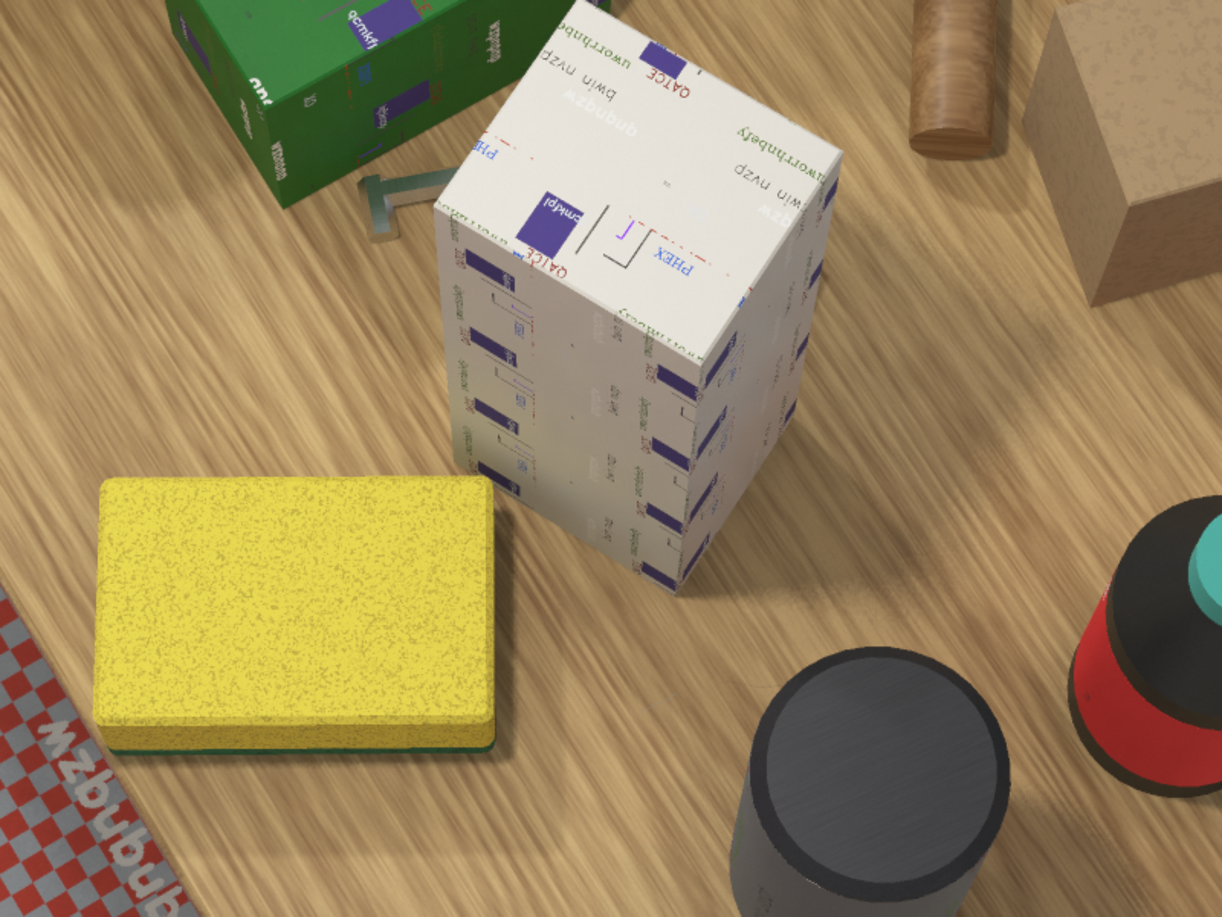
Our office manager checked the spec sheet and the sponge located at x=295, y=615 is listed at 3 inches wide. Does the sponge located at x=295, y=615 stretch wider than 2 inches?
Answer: yep
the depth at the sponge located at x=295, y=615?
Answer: It's 40 inches away.
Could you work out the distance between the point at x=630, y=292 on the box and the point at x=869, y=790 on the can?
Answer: I get 6 inches.
